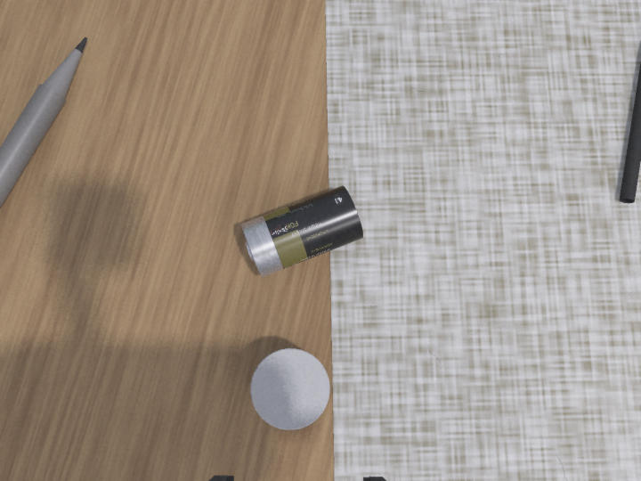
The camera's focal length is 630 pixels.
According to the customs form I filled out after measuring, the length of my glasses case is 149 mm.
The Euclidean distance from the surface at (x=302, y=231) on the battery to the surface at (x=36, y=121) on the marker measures 138 mm.
